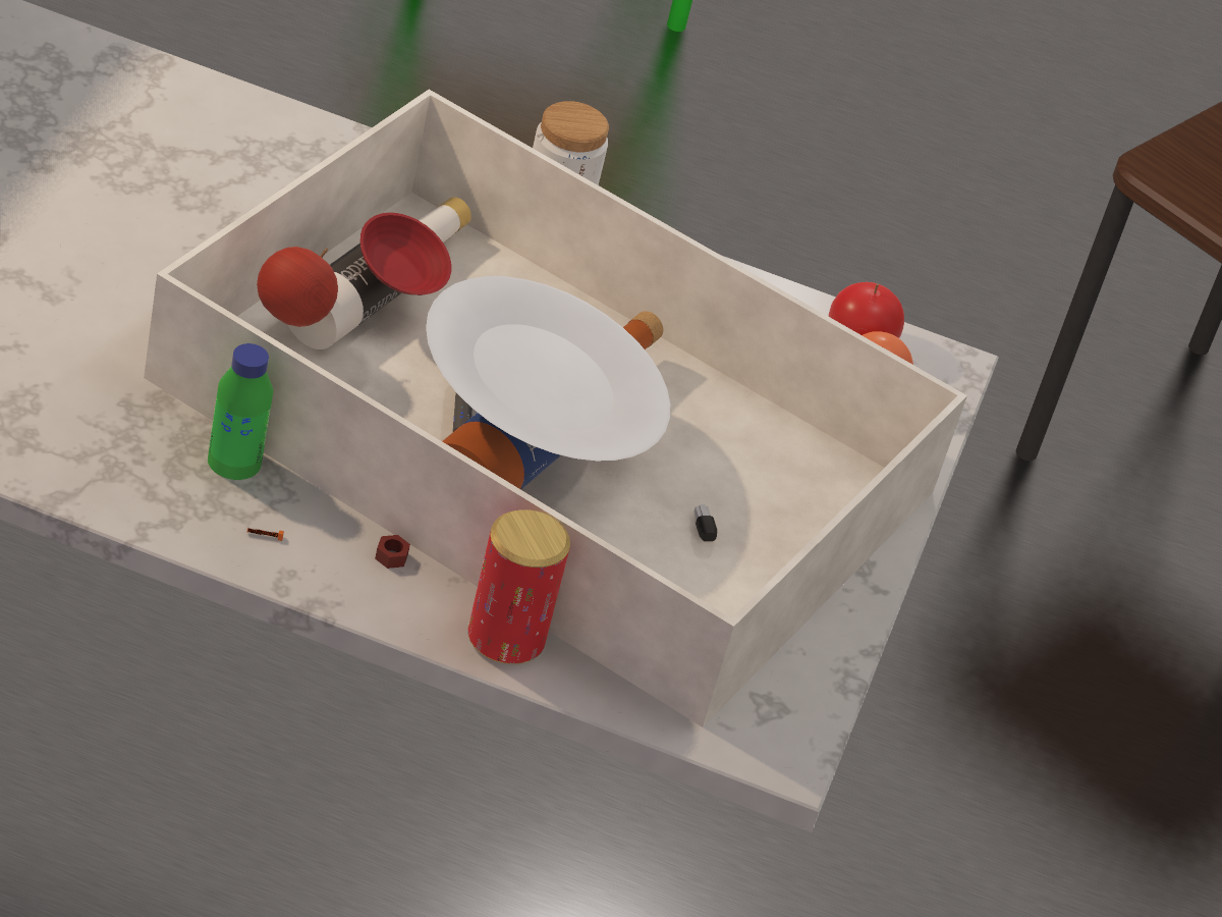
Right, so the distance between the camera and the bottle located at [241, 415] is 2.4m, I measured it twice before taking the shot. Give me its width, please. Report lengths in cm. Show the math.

Depth: about 240.0 cm, as given
Edge pixels: (214, 407), (269, 415)
Apparent span = sqrt((269 - 214)^2 + (415 - 407)^2) = 56 px
Focal length: about 3190 px
Actual span = depth * apparent span / focal length = 240.0 * 56 / 3190 = 4.2 cm
